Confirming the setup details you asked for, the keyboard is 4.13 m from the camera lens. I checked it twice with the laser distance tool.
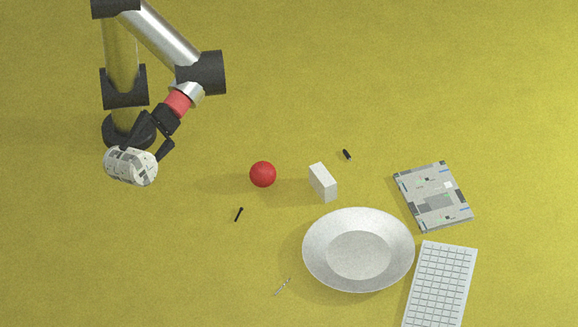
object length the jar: 0.11 m
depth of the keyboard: 4.13 m
